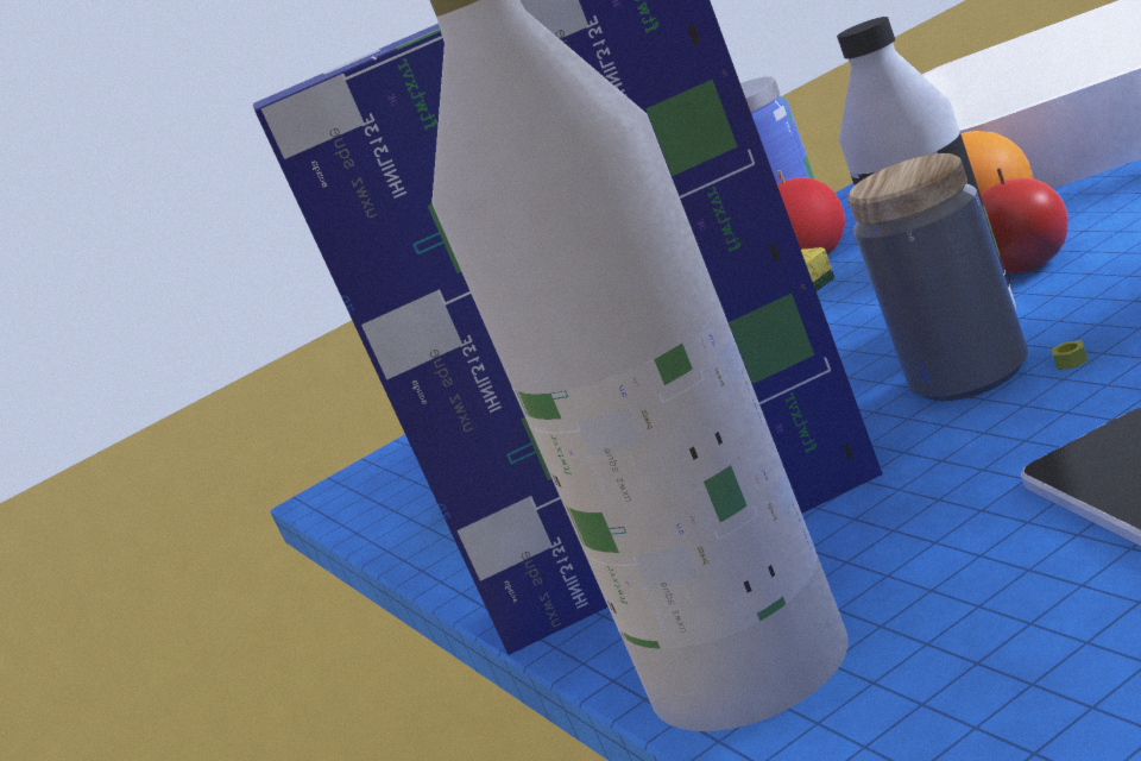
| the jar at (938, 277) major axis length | 12.9 cm |
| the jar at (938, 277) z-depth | 77.8 cm |
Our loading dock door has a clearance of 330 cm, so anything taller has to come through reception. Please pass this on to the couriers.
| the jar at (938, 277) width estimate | 6.5 cm |
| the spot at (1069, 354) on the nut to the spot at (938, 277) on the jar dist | 8 cm |
